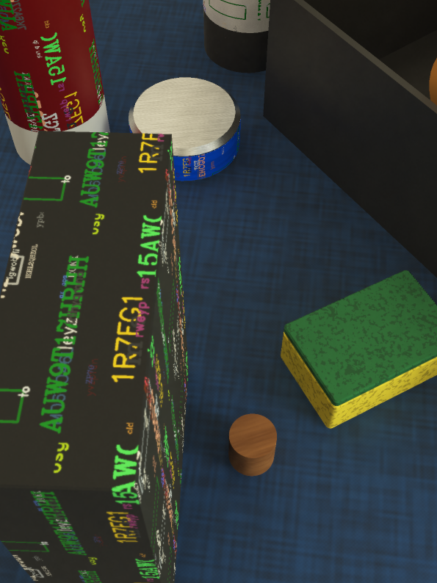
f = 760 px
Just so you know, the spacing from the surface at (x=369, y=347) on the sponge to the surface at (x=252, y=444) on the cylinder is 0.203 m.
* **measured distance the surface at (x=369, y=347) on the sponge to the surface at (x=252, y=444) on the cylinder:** 0.203 m.
